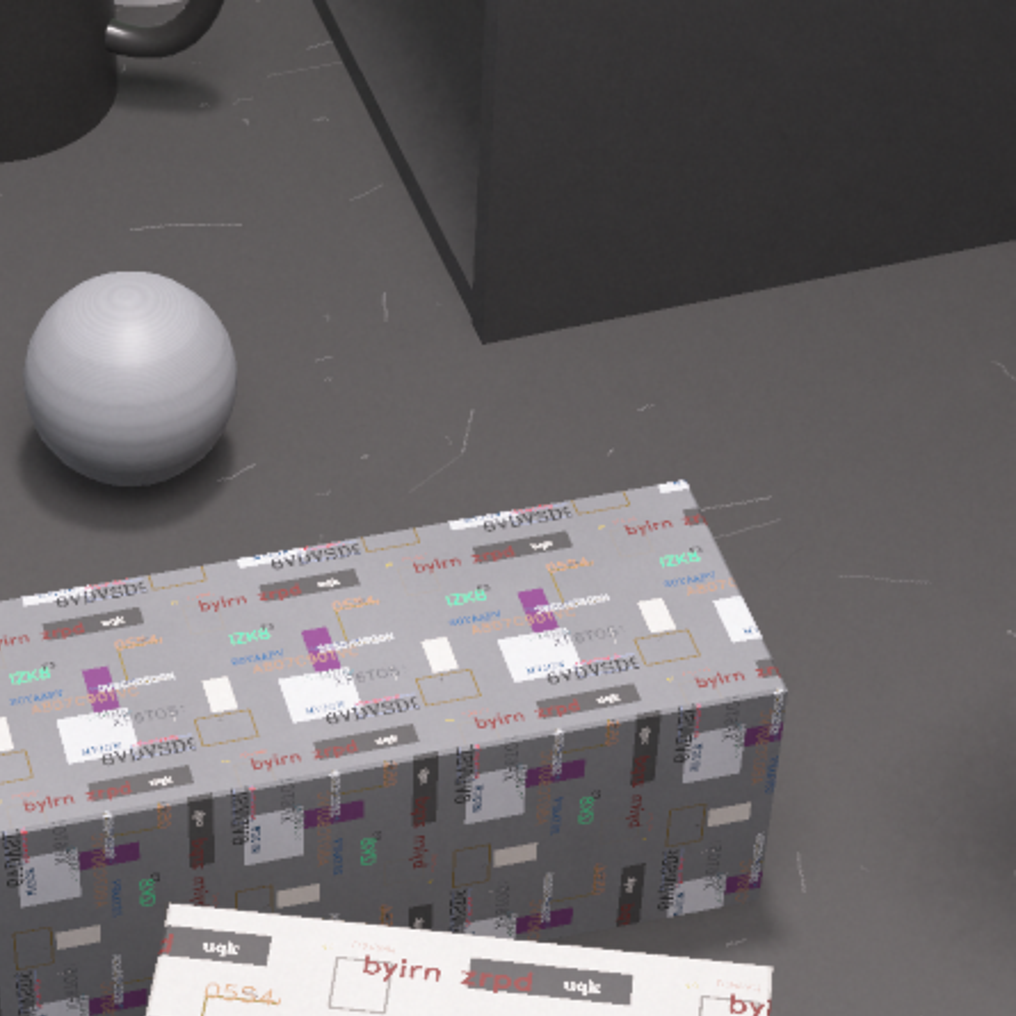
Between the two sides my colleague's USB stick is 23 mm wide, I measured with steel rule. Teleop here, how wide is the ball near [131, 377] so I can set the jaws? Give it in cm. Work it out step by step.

Depth ≈ 92.6 cm
Edges: (23, 379), (236, 379)
Apparent size = 236 − 23 = 213 px
Focal length ≈ 3540 px
True size = depth × apparent size / focal length = 92.6 × 213 / 3540 = 5.6 cm
